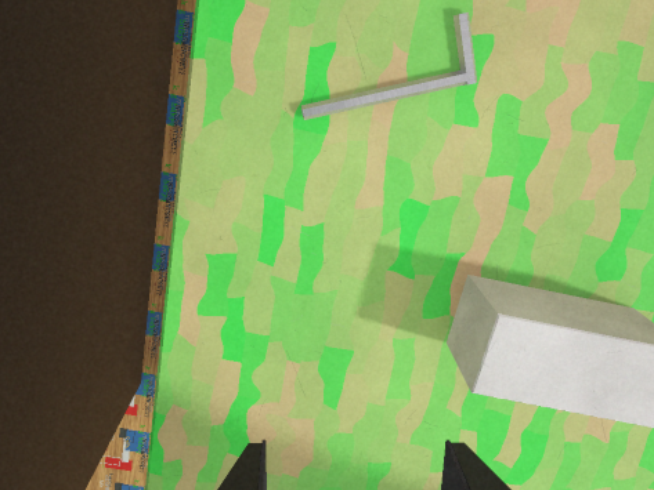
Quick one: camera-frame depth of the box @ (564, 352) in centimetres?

27 cm

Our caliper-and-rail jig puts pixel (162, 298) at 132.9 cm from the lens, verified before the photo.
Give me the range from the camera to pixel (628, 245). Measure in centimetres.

32.5 cm

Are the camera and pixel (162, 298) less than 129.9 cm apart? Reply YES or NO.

NO

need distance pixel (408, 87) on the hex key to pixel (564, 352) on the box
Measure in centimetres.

15.3 cm

